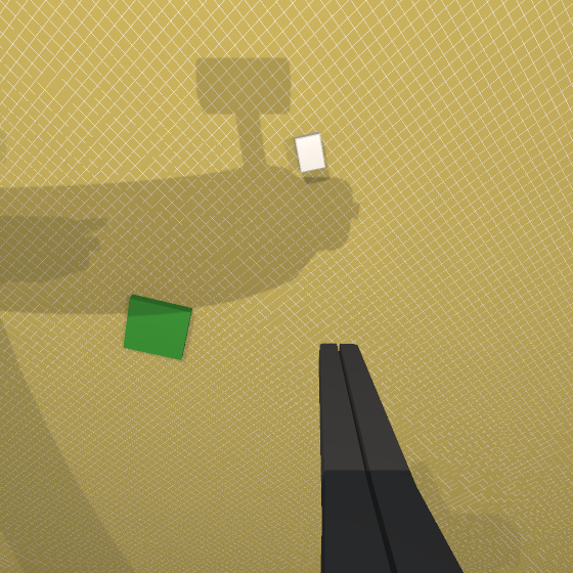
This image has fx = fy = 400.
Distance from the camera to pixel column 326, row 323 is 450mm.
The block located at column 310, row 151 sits 350mm from the camera.
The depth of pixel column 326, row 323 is 450mm.
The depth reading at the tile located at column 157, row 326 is 437mm.
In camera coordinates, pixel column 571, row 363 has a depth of 480mm.
